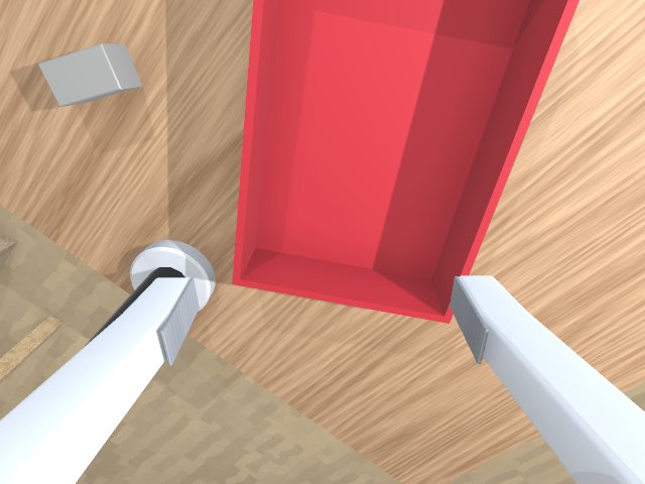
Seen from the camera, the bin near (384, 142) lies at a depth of 0.351m.
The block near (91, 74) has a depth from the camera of 0.309m.
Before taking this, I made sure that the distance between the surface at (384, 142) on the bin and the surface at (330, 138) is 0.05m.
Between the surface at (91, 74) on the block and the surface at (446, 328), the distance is 0.426m.
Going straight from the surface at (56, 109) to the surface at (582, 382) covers 0.441m.
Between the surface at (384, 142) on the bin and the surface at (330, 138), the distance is 0.05m.
